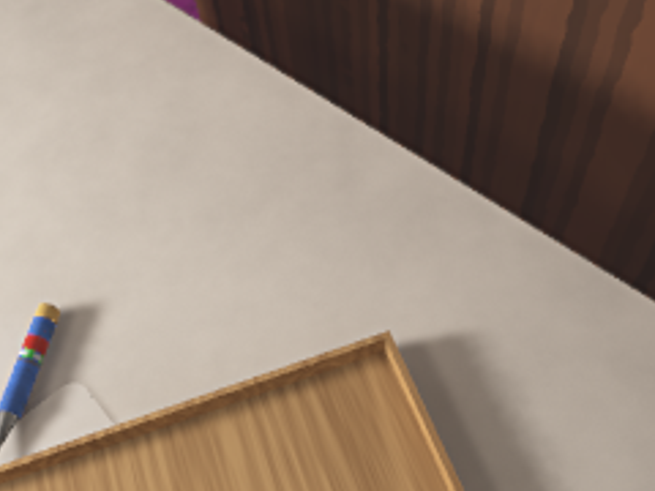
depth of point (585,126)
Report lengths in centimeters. 67 cm
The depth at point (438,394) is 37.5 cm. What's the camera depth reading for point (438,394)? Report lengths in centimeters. 37.5 cm
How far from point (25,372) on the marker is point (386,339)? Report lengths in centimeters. 19.2 cm
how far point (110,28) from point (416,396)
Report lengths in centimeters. 36.4 cm
